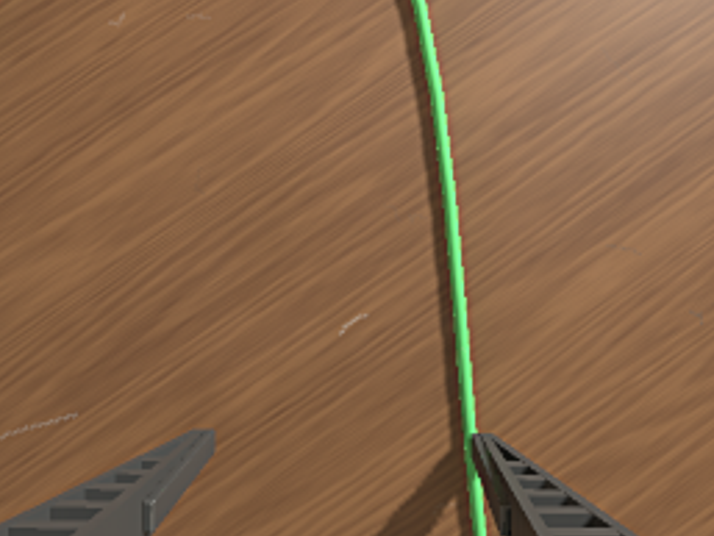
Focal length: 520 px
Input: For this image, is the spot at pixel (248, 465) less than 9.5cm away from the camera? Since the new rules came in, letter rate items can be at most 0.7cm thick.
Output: no
